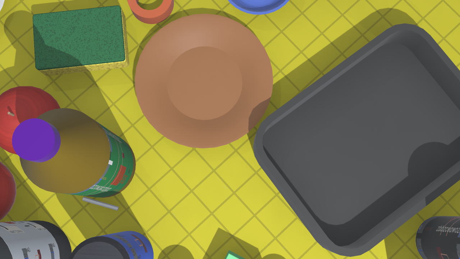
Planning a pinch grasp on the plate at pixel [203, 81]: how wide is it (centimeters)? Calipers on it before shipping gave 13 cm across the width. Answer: 13 cm.
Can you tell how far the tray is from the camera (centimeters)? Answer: 49.3 cm.
